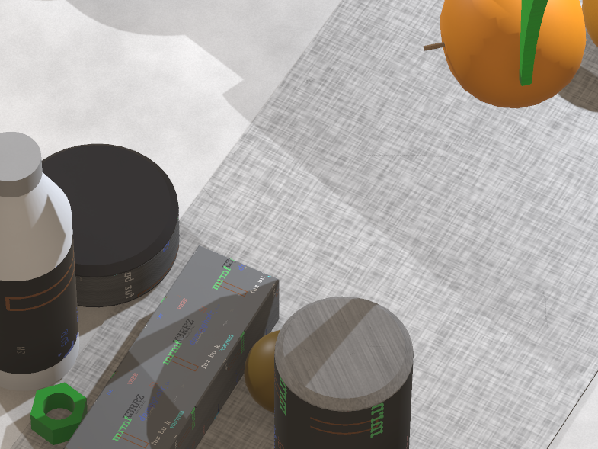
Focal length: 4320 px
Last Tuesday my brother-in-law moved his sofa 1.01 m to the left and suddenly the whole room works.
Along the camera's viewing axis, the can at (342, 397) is 2.03 m out.
